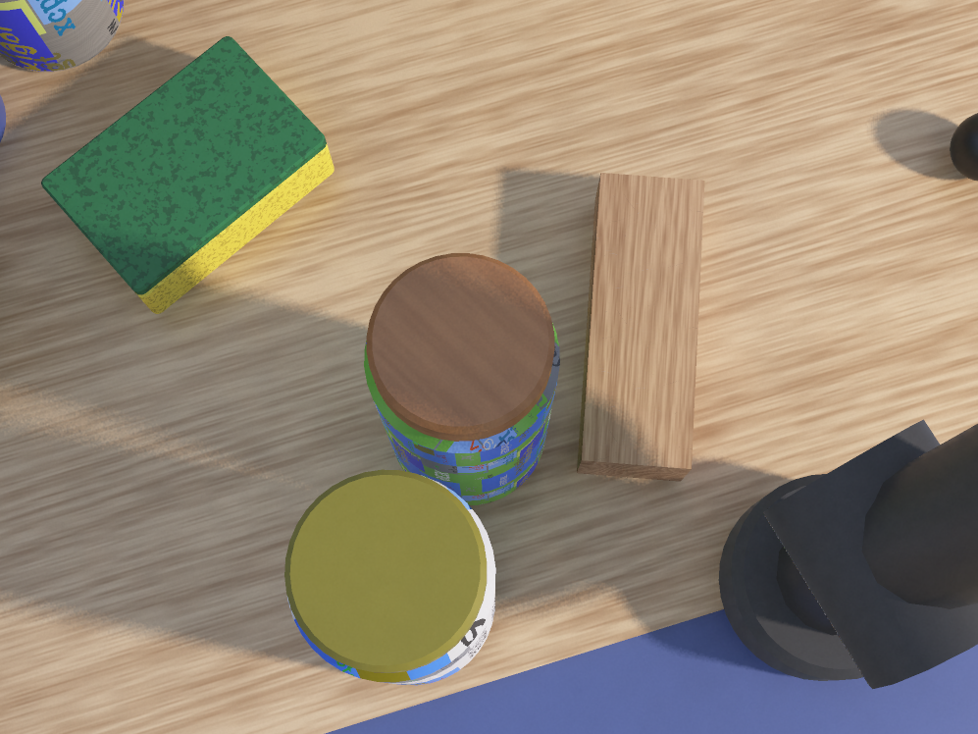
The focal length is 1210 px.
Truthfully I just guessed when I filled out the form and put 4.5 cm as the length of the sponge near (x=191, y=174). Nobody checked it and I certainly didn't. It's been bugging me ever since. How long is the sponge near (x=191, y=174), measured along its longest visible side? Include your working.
Distance ≈ 51.0 cm
Opposite edges: (97, 249), (285, 95)
Size in pixels = sqrt((285 - 97)^2 + (249 - 95)^2) = 243 px
Real size = distance * size in pixels / focal length = 51.0 * 243 / 1210 = 10.2 cm
